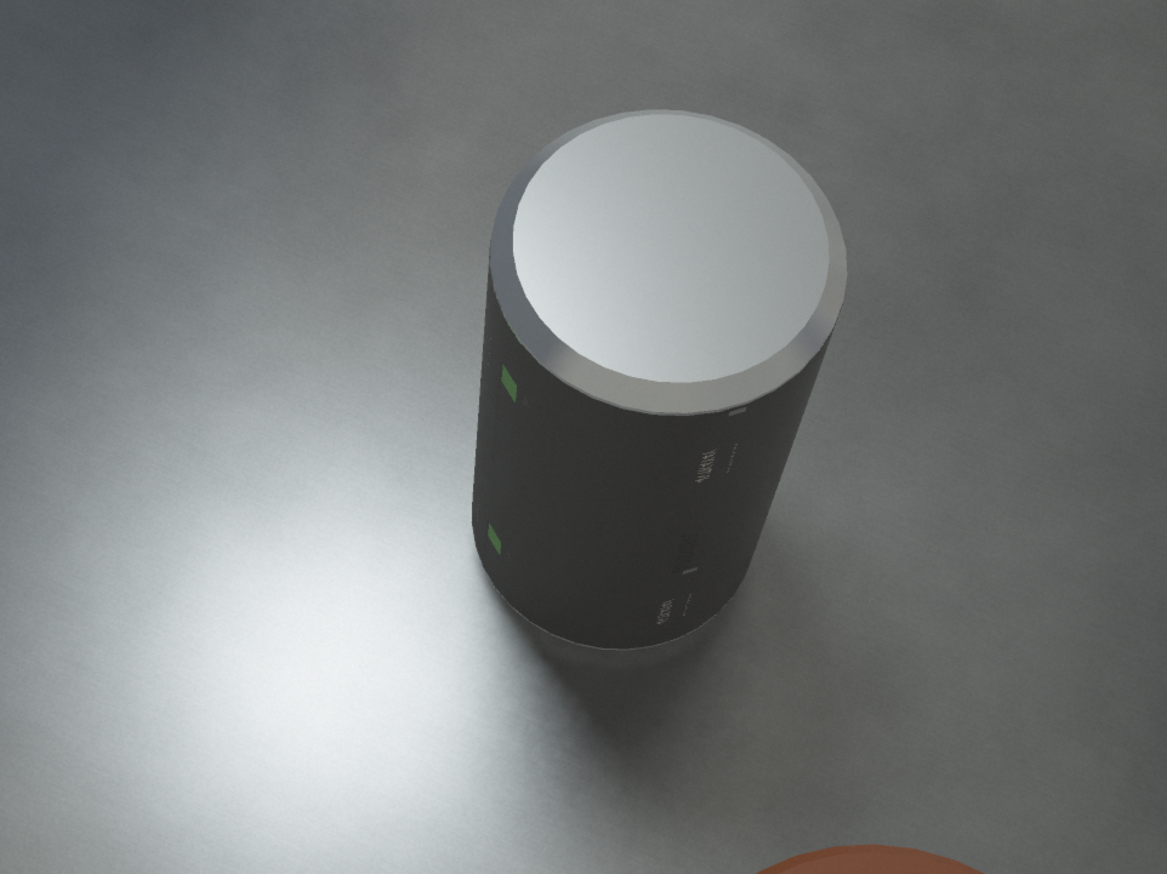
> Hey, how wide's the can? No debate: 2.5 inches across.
2.5 inches
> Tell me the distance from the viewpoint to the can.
15.1 inches
